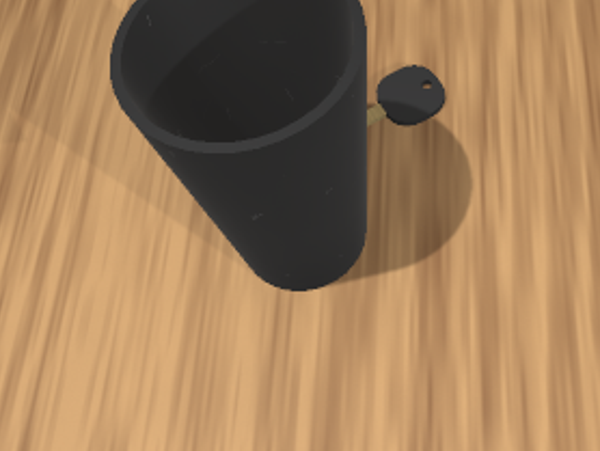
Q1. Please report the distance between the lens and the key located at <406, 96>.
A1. Roughly 32.4 cm

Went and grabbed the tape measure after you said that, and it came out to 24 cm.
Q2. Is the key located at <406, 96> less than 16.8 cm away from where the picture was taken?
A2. No

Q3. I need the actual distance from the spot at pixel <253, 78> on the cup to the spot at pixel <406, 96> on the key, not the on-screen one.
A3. Roughly 5.9 cm

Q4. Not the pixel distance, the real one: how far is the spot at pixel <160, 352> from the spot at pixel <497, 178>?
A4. Roughly 10 cm

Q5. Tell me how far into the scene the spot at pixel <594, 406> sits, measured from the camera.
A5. Roughly 19.5 cm

